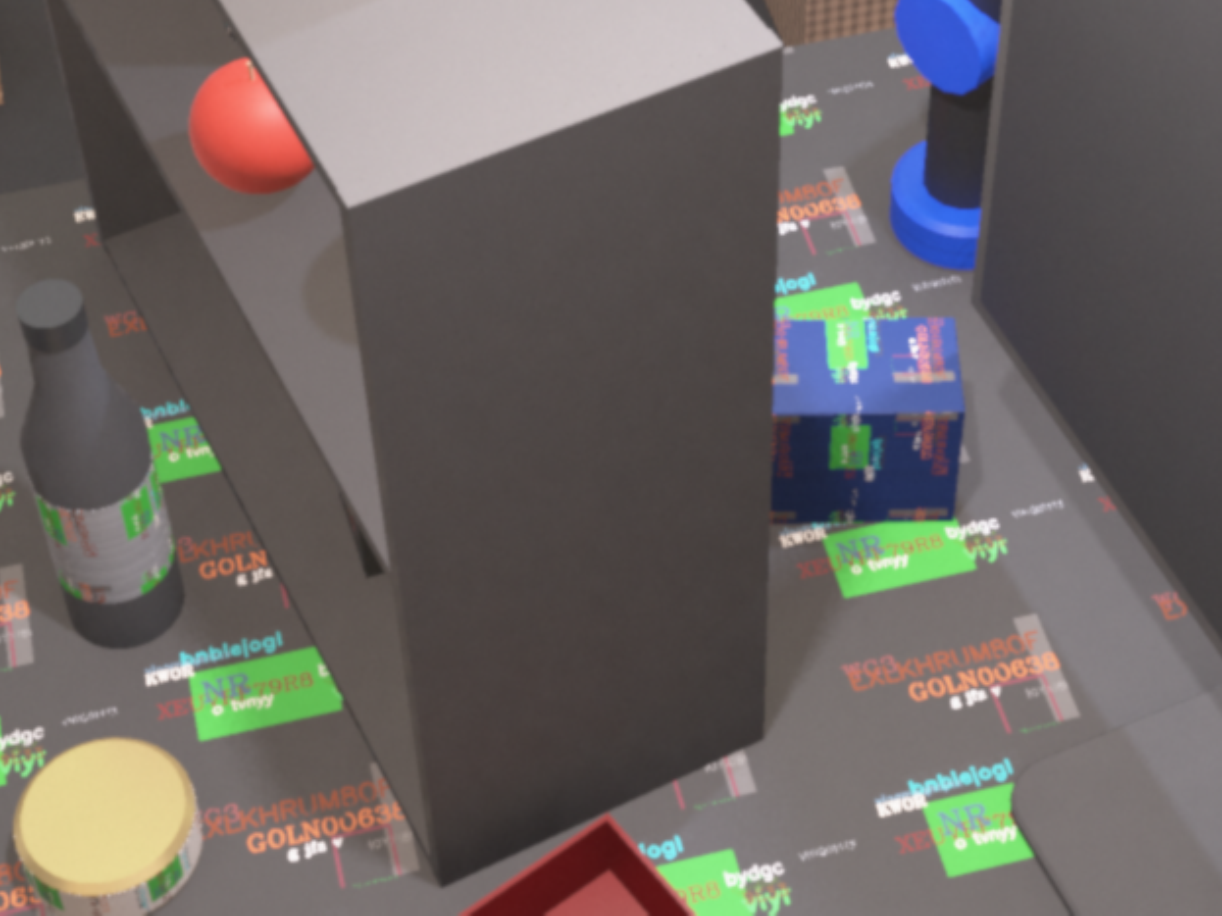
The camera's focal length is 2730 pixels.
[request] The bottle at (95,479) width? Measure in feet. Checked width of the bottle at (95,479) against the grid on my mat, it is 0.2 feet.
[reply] 0.2 feet
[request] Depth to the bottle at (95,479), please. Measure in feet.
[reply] 4.5 feet
